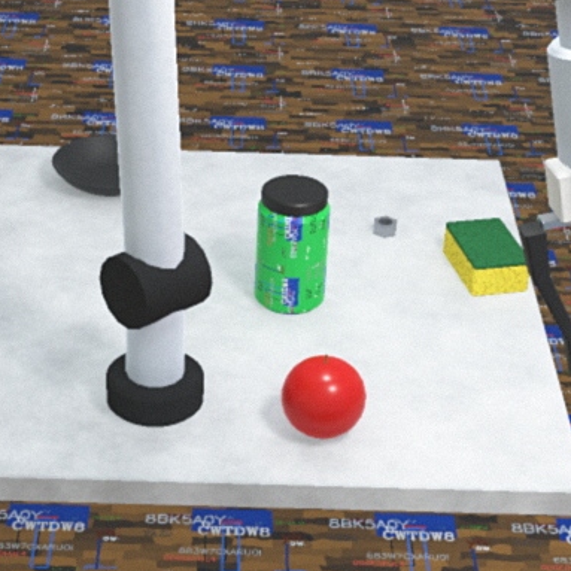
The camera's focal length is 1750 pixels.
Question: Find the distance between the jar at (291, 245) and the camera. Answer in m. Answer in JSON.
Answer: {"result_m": 1.77}

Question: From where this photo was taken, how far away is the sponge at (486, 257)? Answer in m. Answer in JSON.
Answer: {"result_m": 1.86}

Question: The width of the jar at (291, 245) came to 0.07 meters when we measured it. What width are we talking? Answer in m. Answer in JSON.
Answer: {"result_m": 0.07}

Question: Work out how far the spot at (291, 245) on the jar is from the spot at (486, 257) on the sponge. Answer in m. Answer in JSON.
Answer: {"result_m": 0.22}

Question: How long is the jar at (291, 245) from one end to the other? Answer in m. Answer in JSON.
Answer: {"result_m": 0.14}

